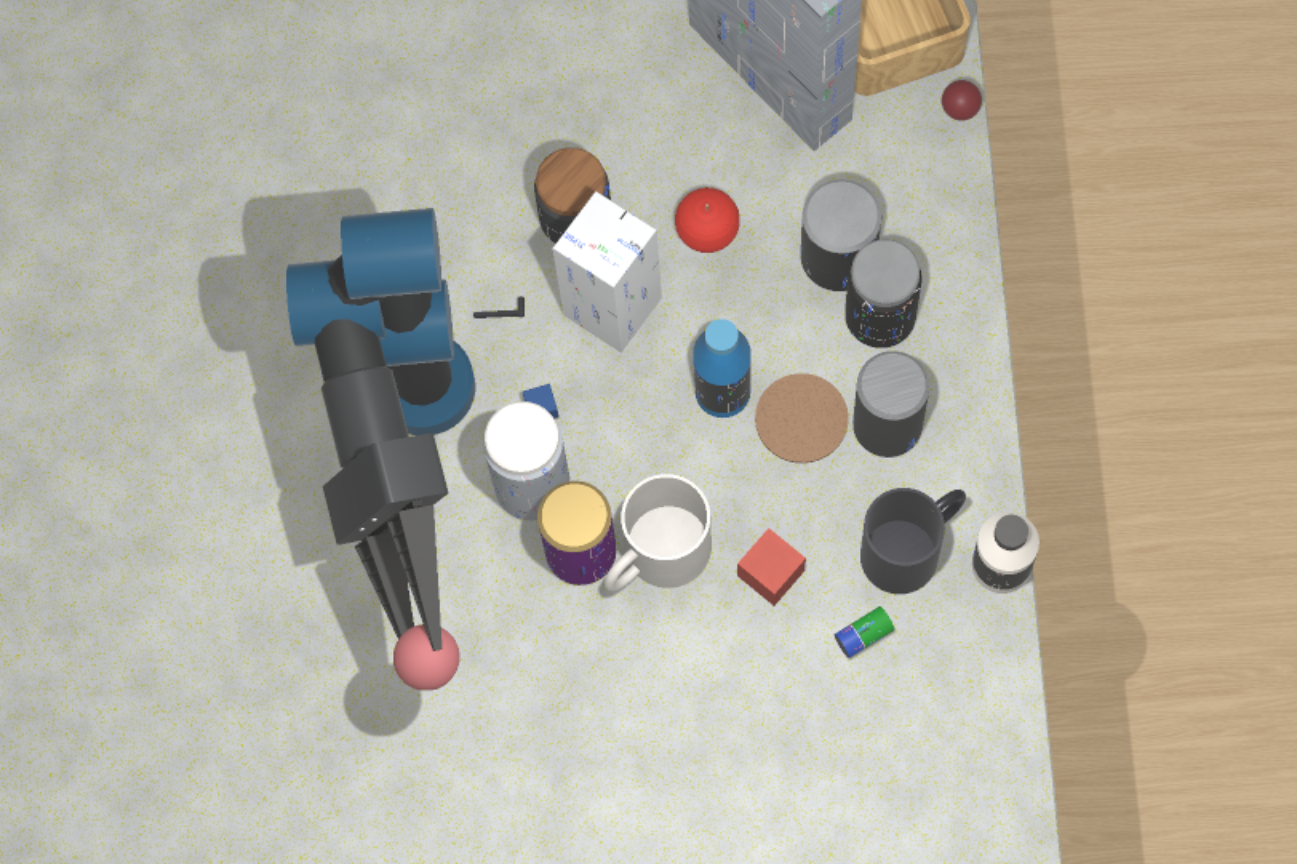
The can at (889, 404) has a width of 6 cm.
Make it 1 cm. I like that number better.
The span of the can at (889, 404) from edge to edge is 6 cm.
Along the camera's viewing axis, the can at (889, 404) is 274 cm out.
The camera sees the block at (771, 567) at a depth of 277 cm.
